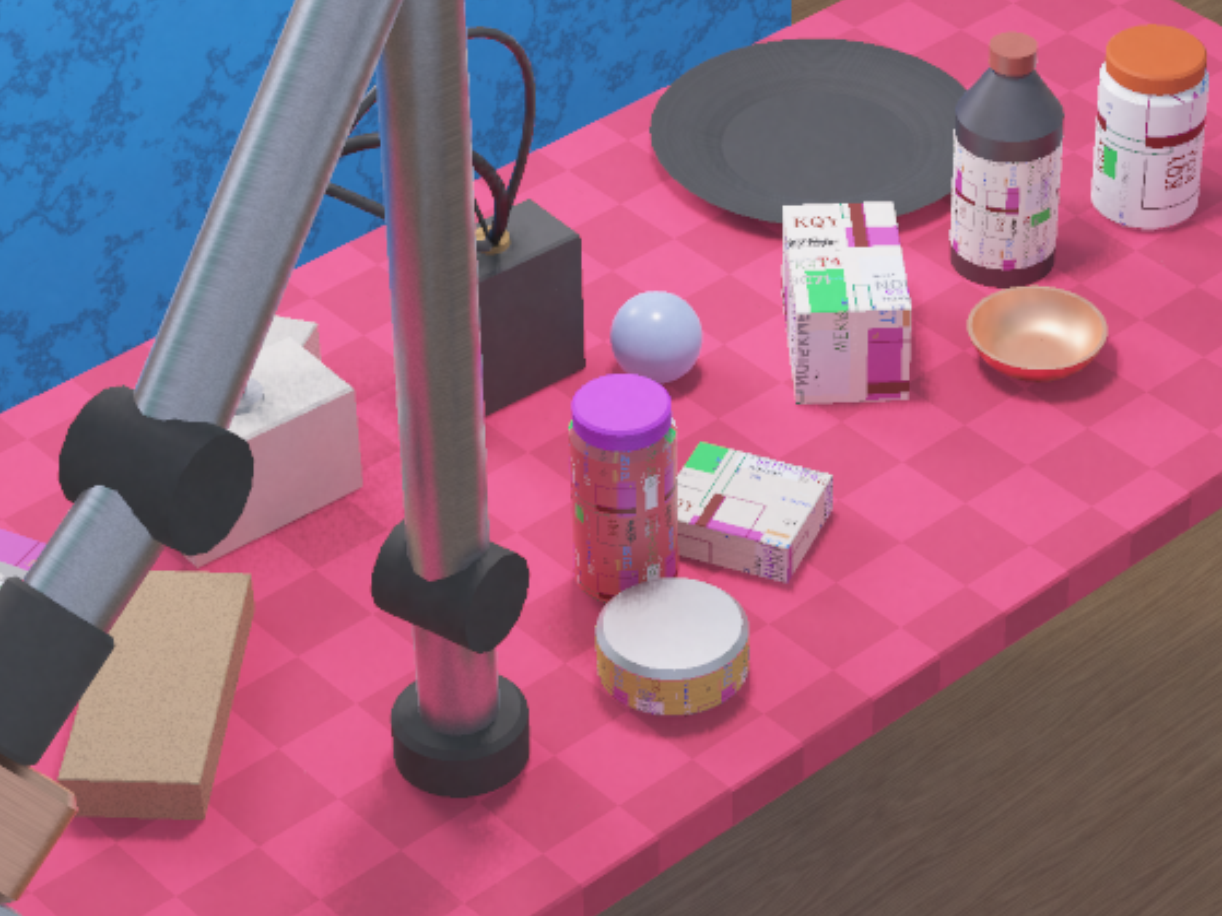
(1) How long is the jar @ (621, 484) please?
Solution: approx. 0.4 feet
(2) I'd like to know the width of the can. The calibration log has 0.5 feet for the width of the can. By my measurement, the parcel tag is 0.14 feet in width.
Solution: 0.5 feet
